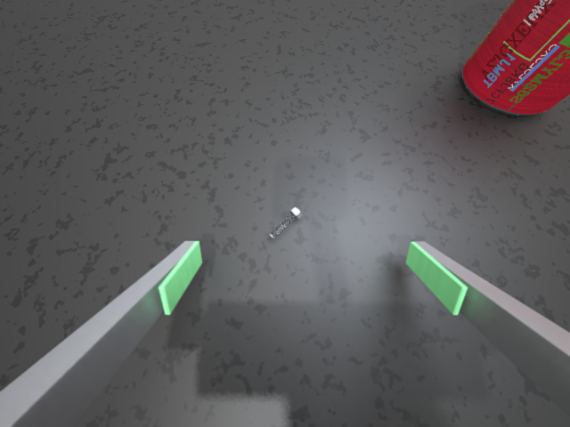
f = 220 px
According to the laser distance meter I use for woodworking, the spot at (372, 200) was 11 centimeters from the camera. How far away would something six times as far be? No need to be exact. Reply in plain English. That comes to 66 centimeters.
